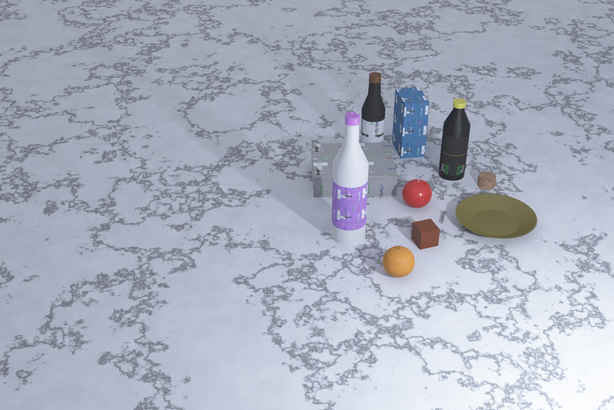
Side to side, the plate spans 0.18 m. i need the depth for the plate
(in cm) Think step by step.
True size = 18.0 cm (given)
Edges: (456, 212), (537, 220)
Size in pixels = sqrt((537 - 456)**2 + (220 - 212)**2) = 81 px
Focal length ~ 780 px
Distance from the camera = focal length * true size / size in pixels = 780 * 18.0 / 81 = 173.3 cm
